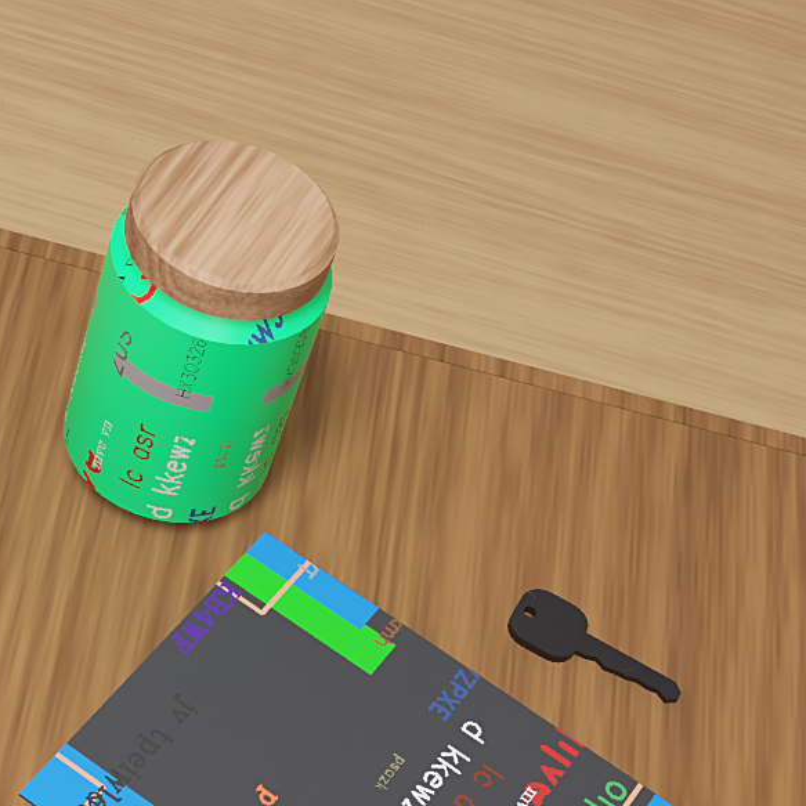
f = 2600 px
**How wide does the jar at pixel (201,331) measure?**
My estimate is 62 millimetres.

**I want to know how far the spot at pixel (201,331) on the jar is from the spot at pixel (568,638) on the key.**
About 155 millimetres.

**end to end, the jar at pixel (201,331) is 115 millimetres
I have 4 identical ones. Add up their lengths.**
It works out to 460 millimetres.

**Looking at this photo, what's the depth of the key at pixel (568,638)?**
The depth is 777 millimetres.

